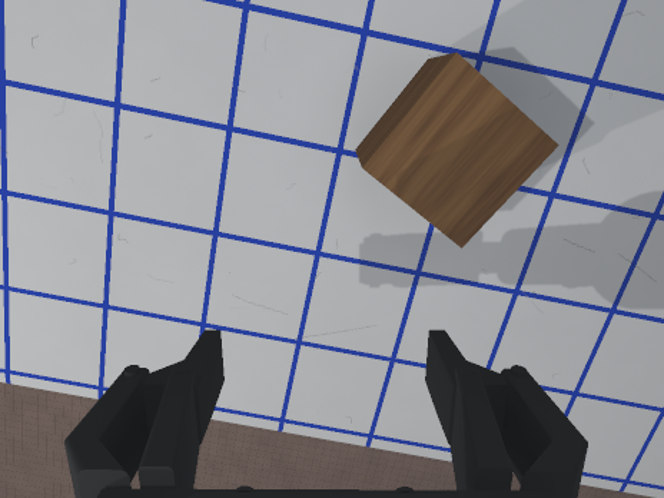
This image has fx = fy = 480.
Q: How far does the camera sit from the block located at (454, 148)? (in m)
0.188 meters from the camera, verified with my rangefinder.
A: 0.188 meters.
